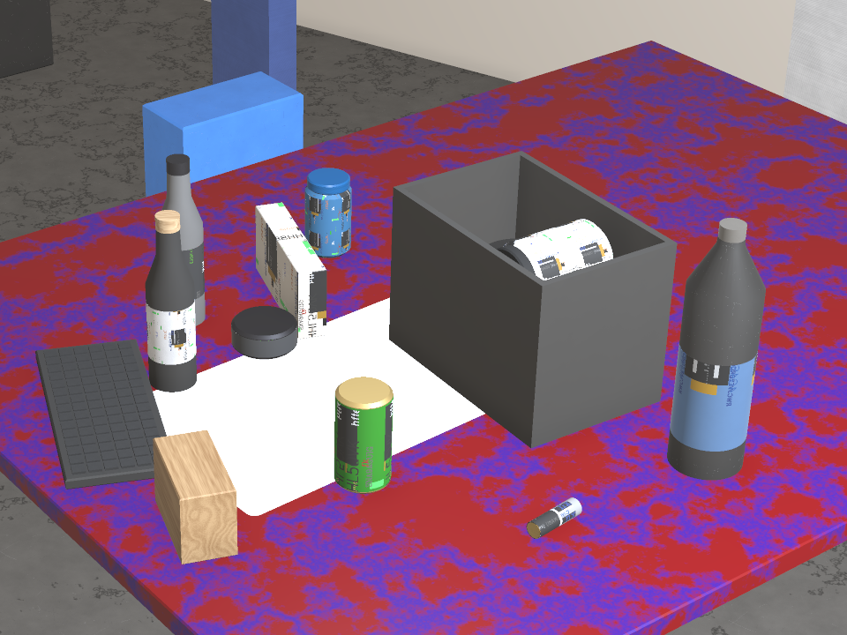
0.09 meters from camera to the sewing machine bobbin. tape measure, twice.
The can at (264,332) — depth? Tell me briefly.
Somewhere near 2.58 meters.

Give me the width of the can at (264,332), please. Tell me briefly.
0.08 meters or so.

